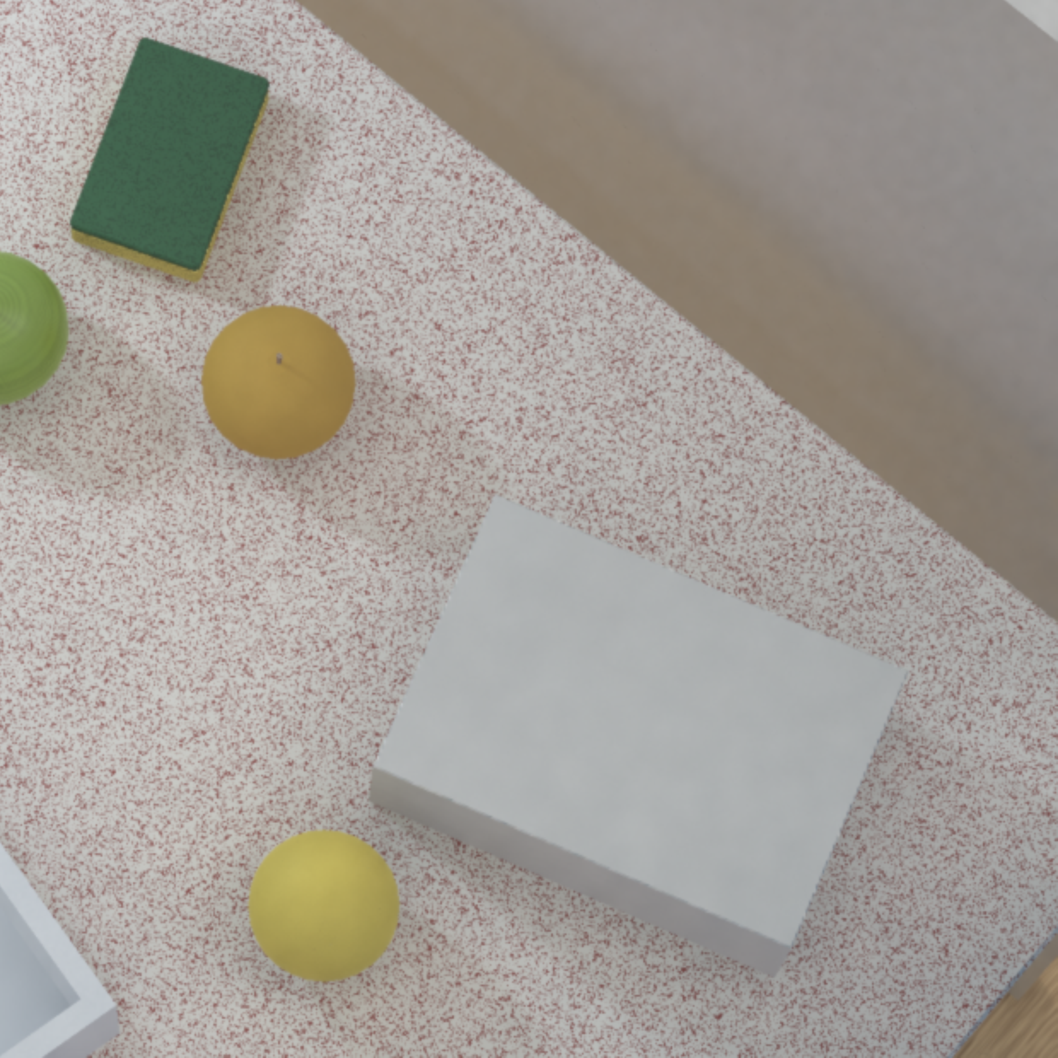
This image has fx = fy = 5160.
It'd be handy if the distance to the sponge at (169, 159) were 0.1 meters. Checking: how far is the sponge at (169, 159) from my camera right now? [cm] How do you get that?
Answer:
Actual span ≈ 6.5 cm
Endpoints: (104, 134), (236, 184)
Span in the image = √((236 - 104)² + (184 - 134)²) = 141 px
Distance from the camera = focal length × actual span / span in the image = 5160 × 6.5 / 141 = 237.9 cm
